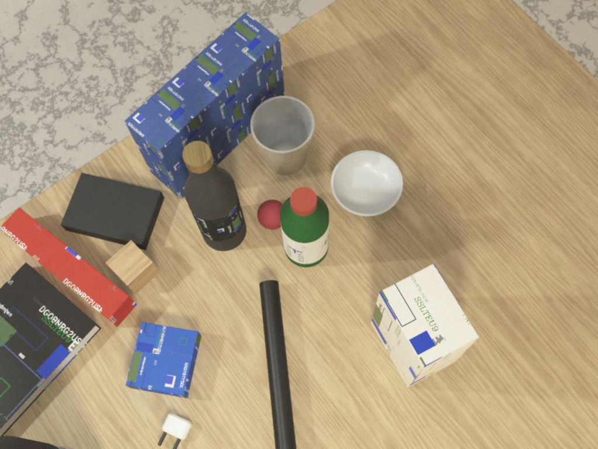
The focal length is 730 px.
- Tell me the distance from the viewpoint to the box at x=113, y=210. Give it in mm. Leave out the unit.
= 968
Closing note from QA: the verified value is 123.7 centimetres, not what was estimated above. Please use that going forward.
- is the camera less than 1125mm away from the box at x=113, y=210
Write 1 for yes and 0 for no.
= 0
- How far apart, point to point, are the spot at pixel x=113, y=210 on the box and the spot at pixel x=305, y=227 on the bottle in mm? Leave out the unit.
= 365
